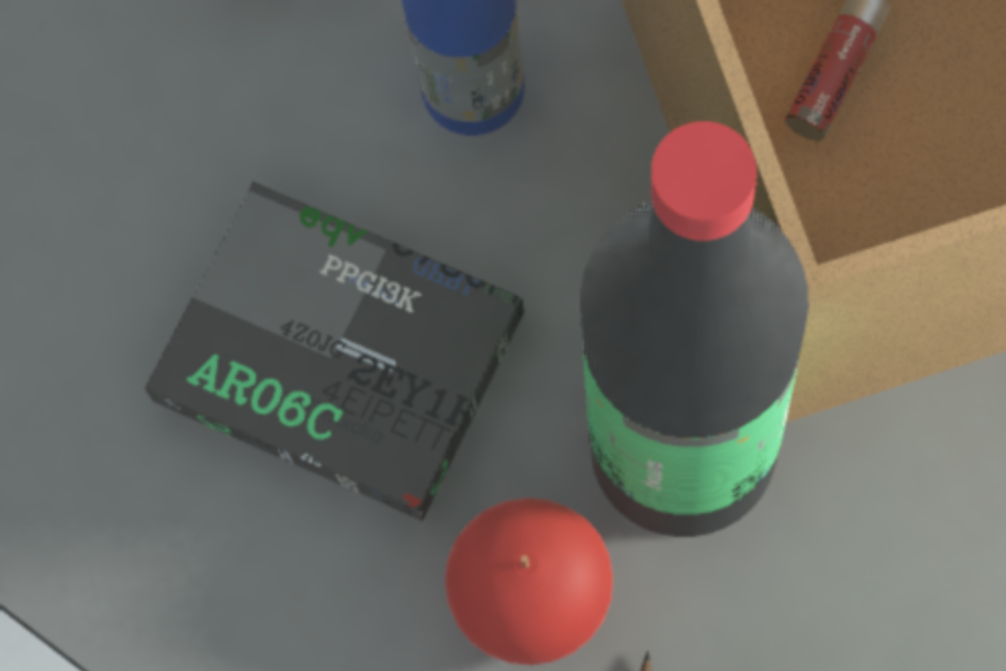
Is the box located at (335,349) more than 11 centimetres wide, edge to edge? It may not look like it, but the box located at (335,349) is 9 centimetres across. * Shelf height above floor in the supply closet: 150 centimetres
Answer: no
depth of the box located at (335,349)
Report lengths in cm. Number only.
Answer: 71
